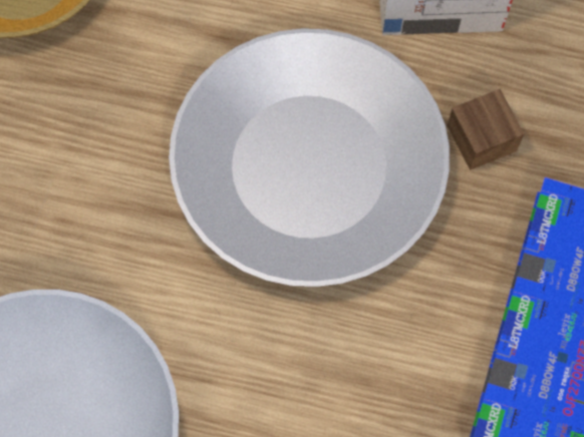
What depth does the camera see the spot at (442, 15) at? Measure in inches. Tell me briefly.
It's about 30.6 inches away.
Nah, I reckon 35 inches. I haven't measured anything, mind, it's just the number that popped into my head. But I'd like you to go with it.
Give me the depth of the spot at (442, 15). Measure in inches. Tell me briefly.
Approximately 30.6 inches.
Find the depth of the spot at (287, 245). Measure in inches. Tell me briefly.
29.2 inches or so.
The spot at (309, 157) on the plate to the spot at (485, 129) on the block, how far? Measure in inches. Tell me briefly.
That's roughly 4.2 inches.
